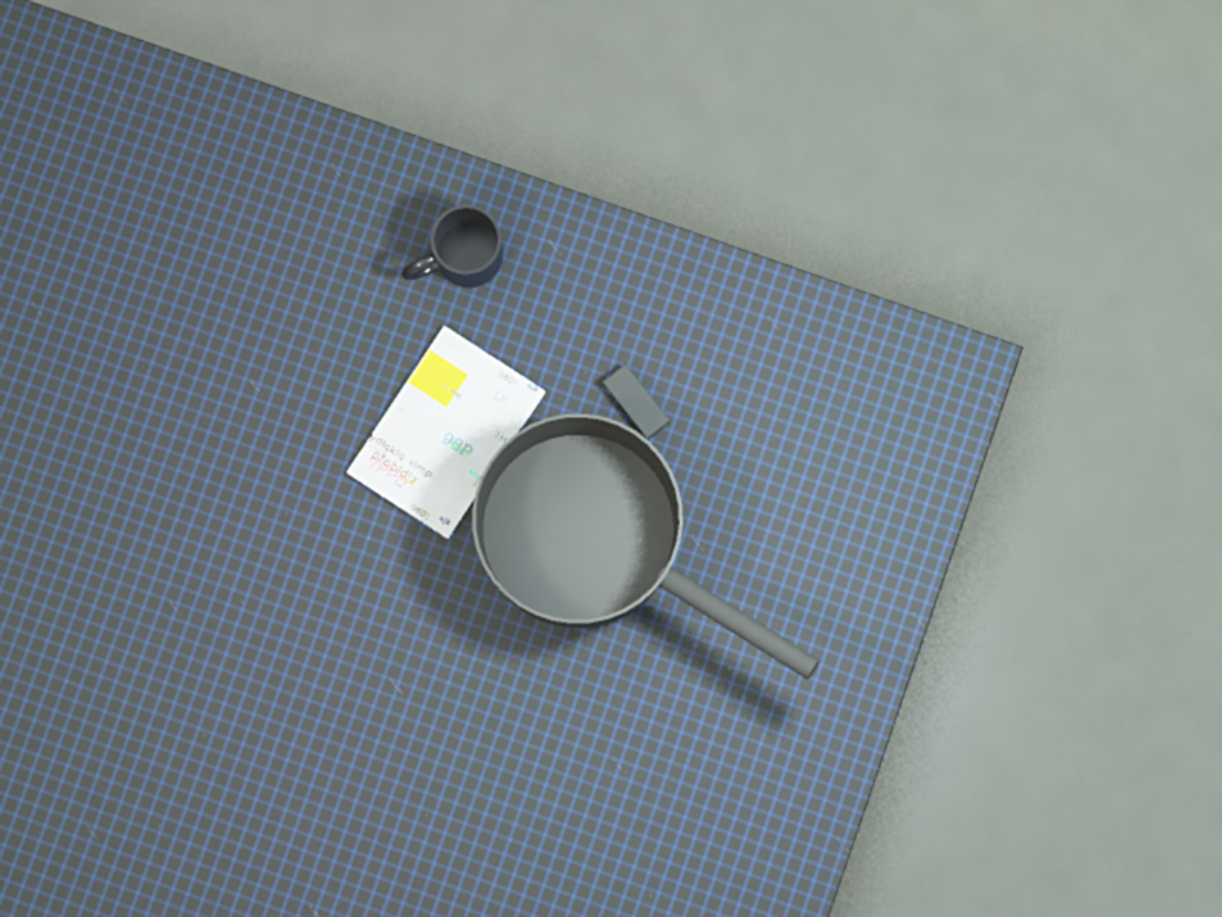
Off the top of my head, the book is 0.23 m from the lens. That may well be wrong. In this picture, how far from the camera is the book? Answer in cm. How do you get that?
Real size ≈ 17.4 cm
Edge pixels: (397, 505), (494, 359)
Size in the image = √((494 − 397)² + (505 − 359)²) = 175 px
Focal length ≈ 3090 px
Depth = focal length × real size ÷ size in the image = 3090 × 17.4 ÷ 175 = 307.2 cm
